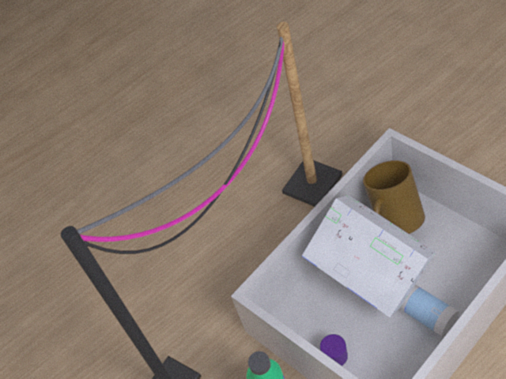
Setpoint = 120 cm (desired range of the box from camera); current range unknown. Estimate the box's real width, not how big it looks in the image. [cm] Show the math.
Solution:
Depth ≈ 114.9 cm
Edges: (320, 224), (414, 285)
Size in pixels = √((414 - 320)² + (285 - 224)²) = 112 px
Focal length ≈ 770 px
Physical size = depth · size in pixels / focal length = 114.9 · 112 / 770 = 16.7 cm
